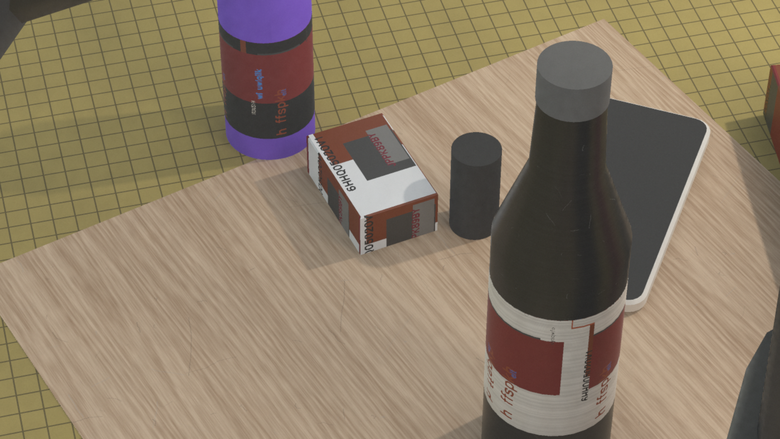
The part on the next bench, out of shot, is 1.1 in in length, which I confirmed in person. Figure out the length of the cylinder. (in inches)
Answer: Approximately 2.2 in.
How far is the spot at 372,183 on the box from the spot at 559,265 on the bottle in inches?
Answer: approx 8.9 in
